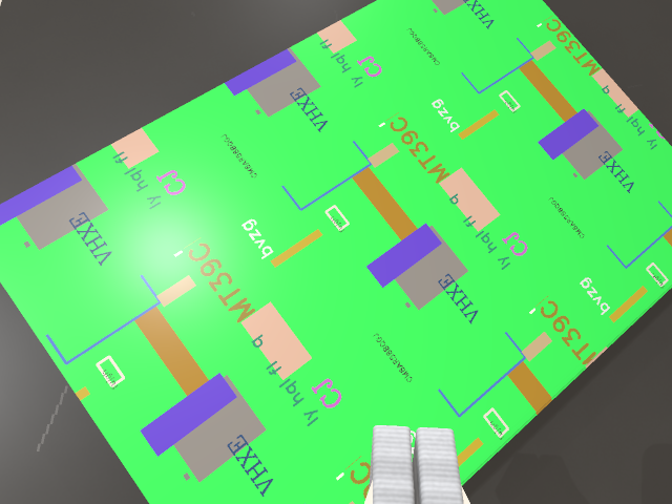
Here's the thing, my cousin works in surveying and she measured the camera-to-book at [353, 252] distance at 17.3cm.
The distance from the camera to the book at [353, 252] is 17.3cm.
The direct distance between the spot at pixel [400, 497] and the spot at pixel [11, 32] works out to 19.8cm.
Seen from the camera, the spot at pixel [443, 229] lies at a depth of 18cm.
